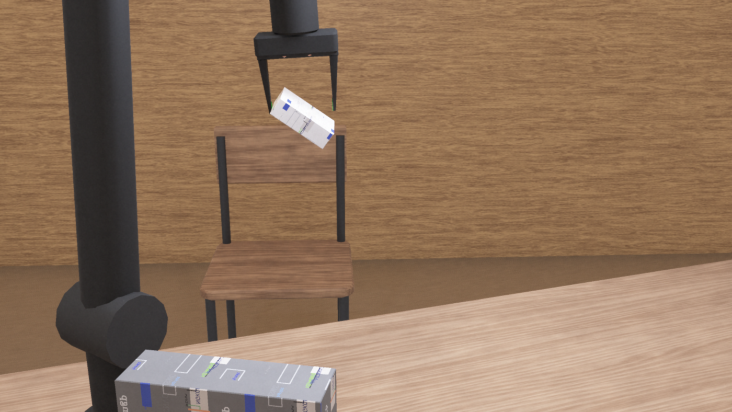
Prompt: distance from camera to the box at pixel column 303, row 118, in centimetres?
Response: 97.8

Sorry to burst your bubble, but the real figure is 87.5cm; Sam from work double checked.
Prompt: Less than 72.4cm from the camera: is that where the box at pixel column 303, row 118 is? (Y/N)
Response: N

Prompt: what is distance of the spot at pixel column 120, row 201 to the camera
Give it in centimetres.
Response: 66.5

